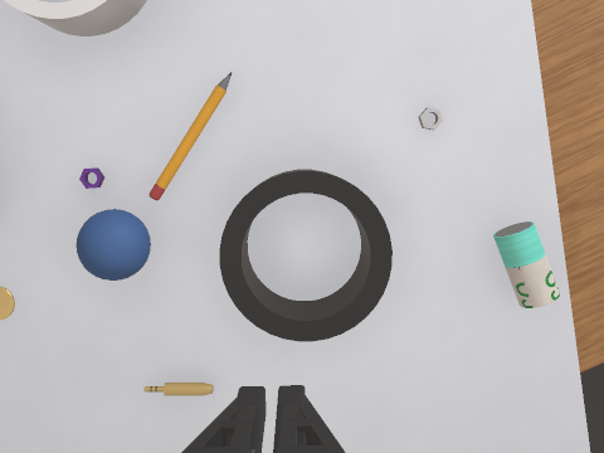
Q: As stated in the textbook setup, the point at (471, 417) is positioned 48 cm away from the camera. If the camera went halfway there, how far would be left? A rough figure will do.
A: It works out to 24 cm.
